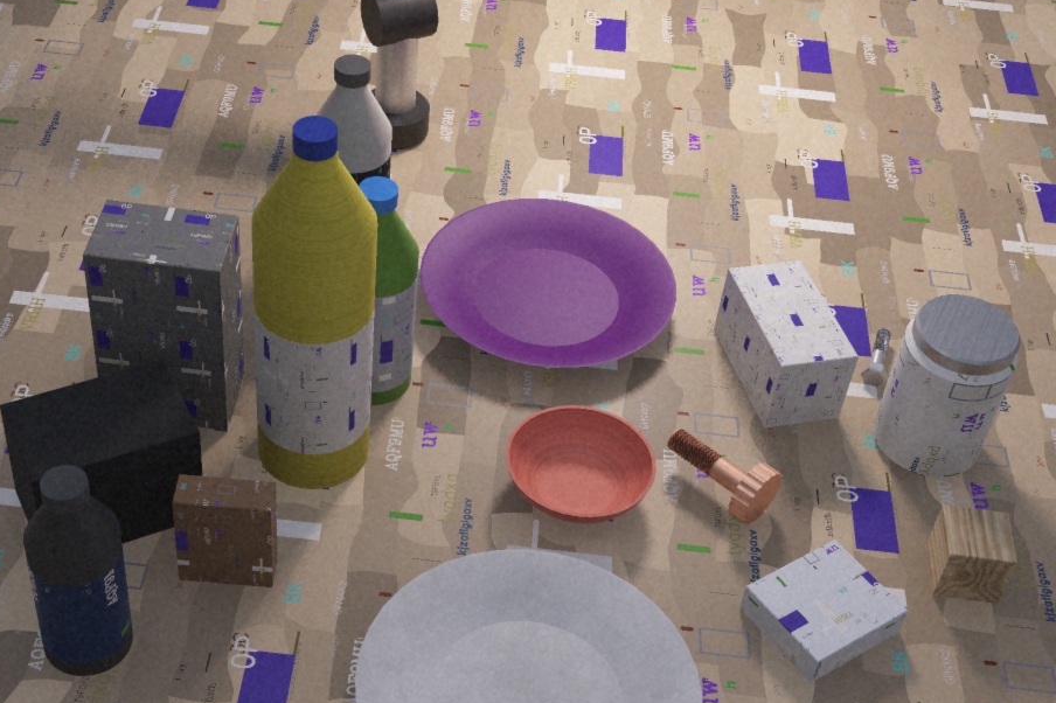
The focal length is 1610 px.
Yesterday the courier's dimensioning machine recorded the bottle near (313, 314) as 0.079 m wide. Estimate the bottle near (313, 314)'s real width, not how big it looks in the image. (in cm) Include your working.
Physical size ≈ 7.9 cm (as stated)
There's nothing to calculate: the width is 7.9 cm.
